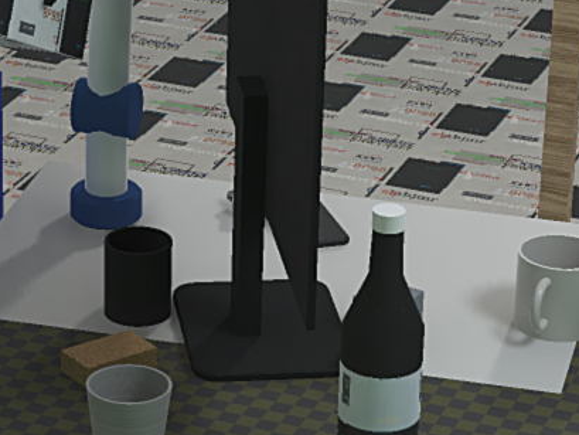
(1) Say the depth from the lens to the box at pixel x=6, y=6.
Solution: 2.74 m.
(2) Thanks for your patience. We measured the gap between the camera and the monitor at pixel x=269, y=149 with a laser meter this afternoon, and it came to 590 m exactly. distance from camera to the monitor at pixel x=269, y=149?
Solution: Roughly 2.88 m. The 590 m figure must have the wrong number or unit.
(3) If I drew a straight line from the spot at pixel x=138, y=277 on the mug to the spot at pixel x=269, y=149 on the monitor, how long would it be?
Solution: 0.22 m.
